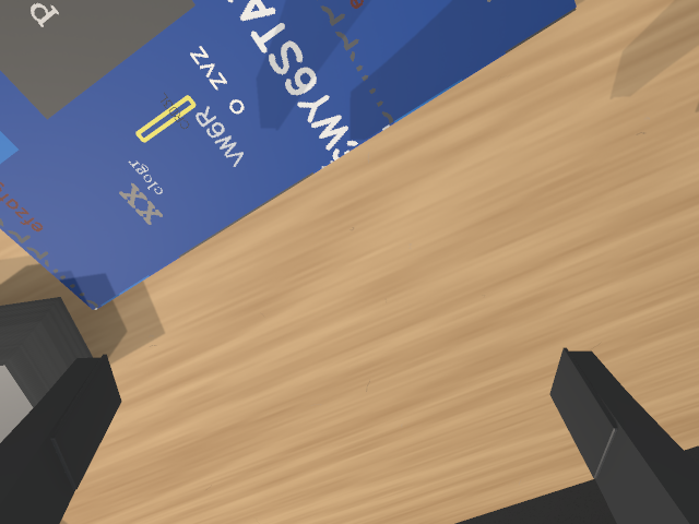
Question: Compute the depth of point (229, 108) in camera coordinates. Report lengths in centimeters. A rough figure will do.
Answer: 16

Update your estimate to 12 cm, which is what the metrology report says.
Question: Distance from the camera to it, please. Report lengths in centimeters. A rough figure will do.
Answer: 12

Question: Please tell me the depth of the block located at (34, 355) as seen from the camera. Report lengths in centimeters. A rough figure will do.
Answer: 14

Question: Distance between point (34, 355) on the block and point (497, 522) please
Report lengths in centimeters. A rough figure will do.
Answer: 110

